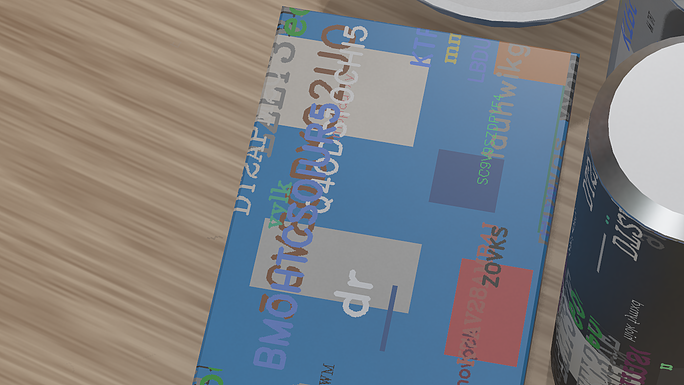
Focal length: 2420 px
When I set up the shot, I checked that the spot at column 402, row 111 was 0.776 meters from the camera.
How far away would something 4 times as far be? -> It works out to 3.104 meters.
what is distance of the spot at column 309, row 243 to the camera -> 0.755 meters.
